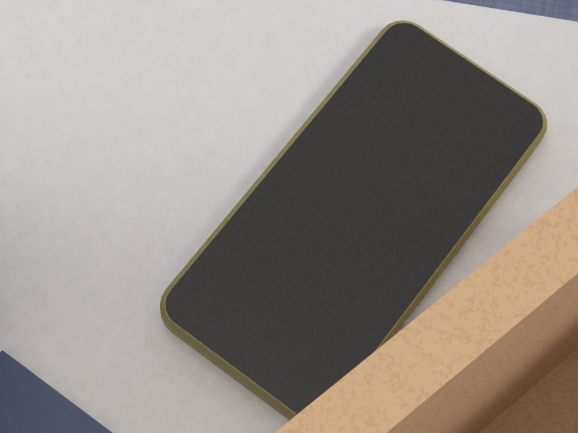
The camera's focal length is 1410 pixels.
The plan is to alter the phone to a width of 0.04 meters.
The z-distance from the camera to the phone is 0.51 meters.
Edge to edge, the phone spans 0.07 meters.
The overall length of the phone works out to 0.15 meters.
